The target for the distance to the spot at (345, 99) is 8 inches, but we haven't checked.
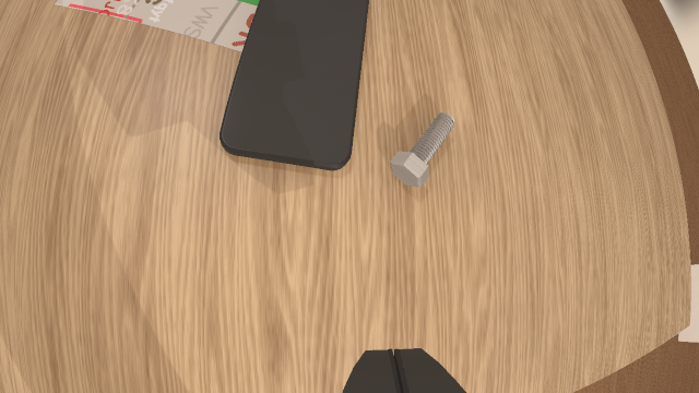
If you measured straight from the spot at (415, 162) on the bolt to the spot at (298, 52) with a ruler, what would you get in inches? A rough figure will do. 4 inches
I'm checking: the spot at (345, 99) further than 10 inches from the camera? no
